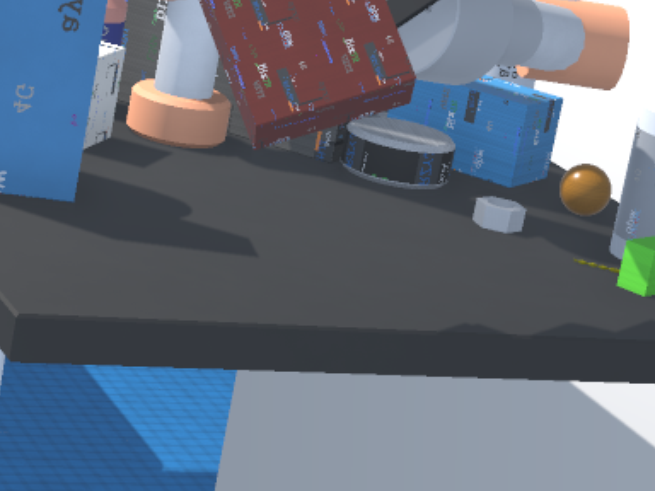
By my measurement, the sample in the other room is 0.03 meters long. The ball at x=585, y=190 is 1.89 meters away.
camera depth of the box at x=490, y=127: 1.96 meters.
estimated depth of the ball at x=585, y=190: 1.89 meters.
